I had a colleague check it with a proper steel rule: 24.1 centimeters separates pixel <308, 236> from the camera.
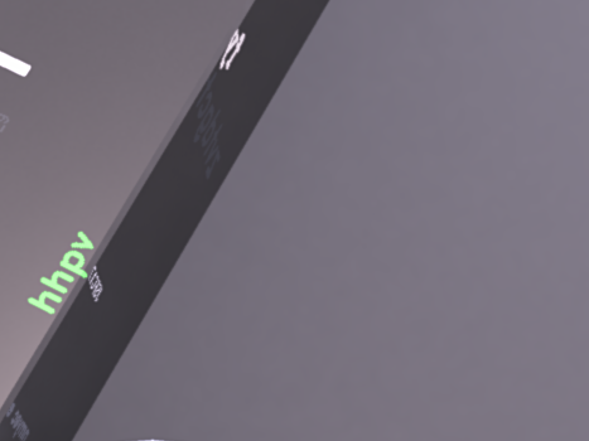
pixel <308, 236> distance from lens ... 24.1 centimeters
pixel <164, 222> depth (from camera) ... 22.5 centimeters
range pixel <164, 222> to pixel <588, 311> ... 5.6 centimeters
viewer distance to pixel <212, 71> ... 21.4 centimeters
